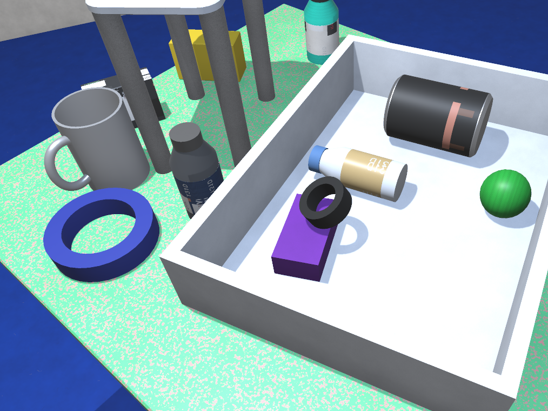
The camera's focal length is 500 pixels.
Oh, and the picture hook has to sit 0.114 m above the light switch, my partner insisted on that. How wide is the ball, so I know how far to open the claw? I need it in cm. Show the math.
Depth ≈ 50.9 cm
Opposite edges: (483, 182), (527, 204)
Apparent size = √((527 - 483)² + (204 - 182)²) = 49 px
True size = depth × apparent size / focal length = 50.9 × 49 / 500 = 5.0 cm
